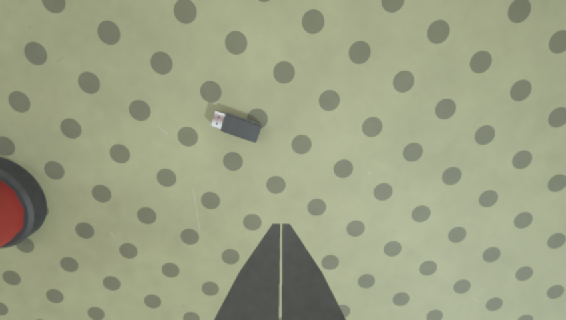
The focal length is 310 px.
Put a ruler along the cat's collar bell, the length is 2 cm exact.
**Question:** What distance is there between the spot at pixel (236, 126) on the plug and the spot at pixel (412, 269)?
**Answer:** 24 cm

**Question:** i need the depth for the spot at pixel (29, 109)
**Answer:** 27.8 cm

